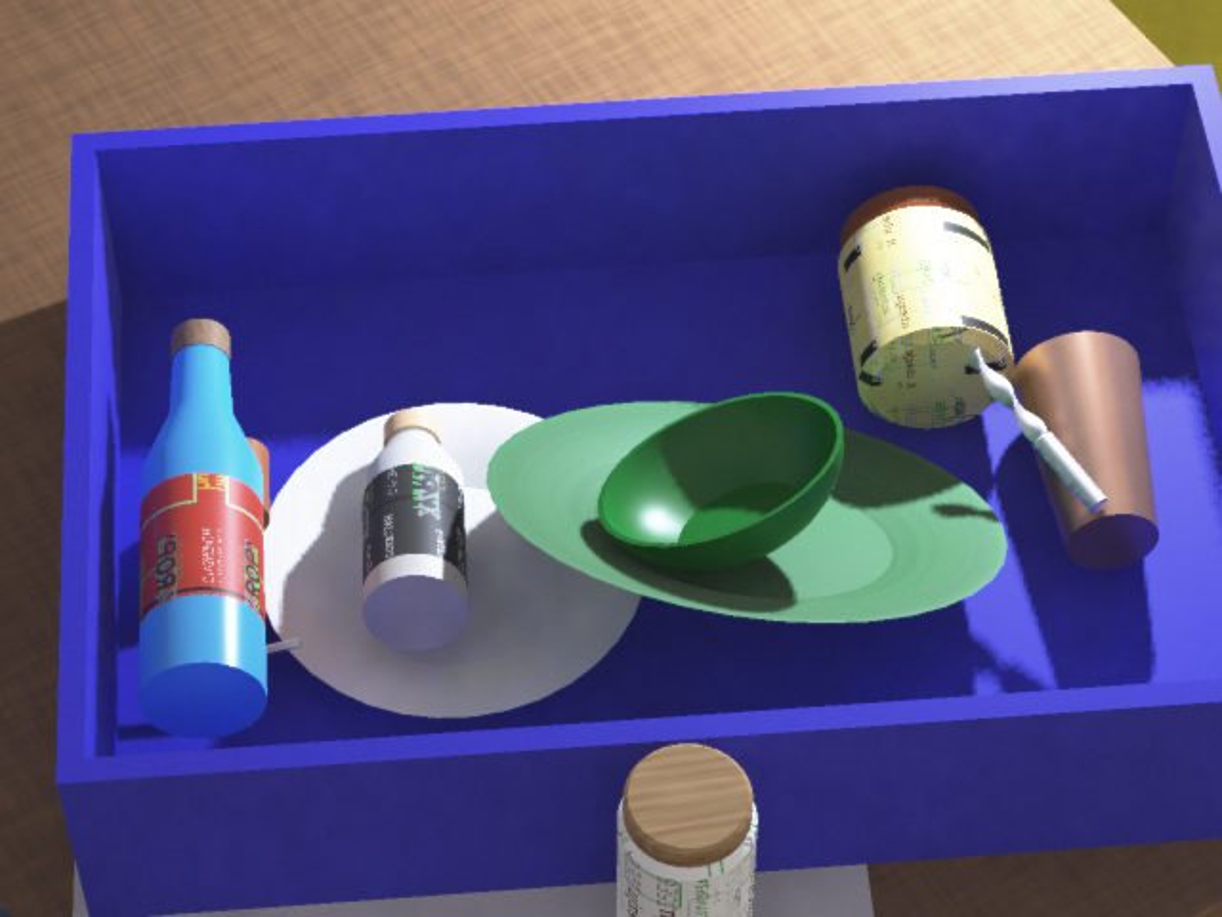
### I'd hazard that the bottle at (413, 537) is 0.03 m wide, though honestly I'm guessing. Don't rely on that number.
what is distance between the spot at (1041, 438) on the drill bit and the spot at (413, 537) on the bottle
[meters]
0.32

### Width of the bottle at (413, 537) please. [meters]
0.05

